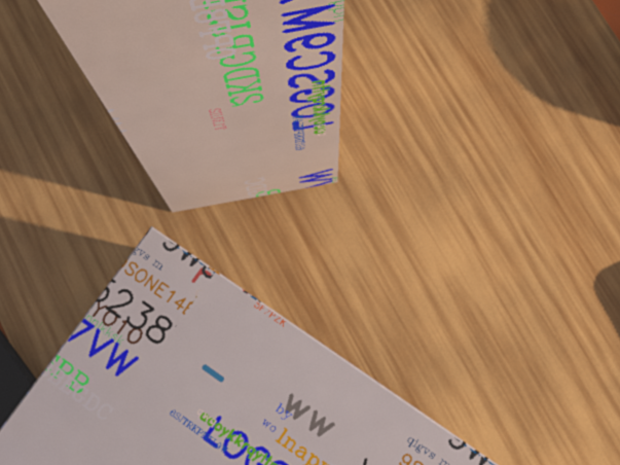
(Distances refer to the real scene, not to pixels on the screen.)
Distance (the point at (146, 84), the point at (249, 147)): 7.8 cm
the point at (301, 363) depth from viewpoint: 34.6 cm
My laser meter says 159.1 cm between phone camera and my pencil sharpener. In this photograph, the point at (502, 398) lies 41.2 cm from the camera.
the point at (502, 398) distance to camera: 41.2 cm
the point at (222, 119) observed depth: 33.5 cm
